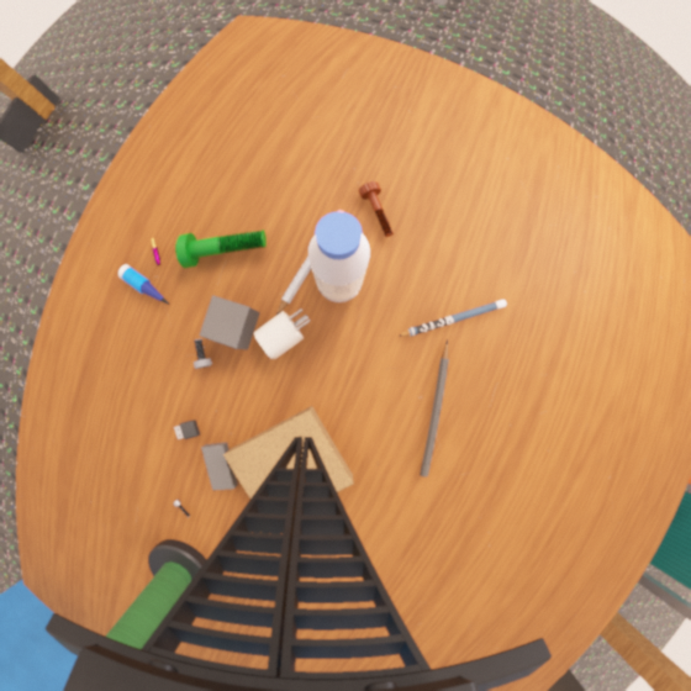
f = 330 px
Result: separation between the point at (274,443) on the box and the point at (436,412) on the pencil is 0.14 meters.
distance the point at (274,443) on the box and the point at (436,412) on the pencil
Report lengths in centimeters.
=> I get 14 centimeters.
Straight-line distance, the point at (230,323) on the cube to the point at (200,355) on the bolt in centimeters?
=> Straight line: 5 centimeters.
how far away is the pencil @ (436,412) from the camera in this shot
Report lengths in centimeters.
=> The camera is 27.3 centimeters from the pencil @ (436,412).
